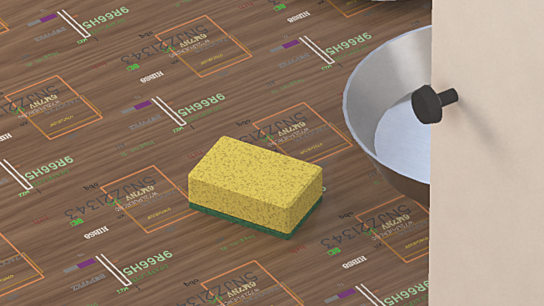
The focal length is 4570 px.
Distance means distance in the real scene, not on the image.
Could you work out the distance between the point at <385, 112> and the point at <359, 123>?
Straight line: 0.05 m.
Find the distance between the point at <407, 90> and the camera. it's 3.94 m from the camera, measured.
3.94 m.
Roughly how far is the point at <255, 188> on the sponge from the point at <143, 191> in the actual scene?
It comes to 0.11 m.
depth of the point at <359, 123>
3.87 m.
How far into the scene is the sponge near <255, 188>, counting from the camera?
It's 3.79 m away.
